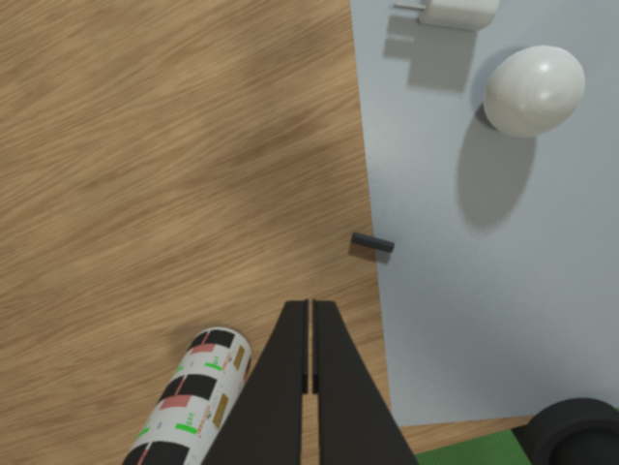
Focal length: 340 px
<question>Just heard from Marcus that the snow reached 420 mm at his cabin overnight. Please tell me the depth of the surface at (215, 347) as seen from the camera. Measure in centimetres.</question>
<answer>The surface at (215, 347) sits about 26.5 cm away.</answer>
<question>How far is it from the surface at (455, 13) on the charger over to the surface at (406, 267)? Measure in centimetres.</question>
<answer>roughly 17 cm</answer>
